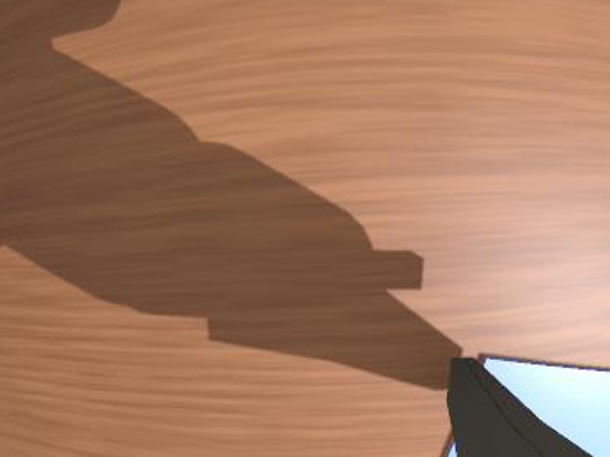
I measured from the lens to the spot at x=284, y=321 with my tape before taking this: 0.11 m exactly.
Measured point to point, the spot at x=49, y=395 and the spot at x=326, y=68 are 0.142 m apart.
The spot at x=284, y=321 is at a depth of 0.11 m.
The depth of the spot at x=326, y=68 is 0.097 m.
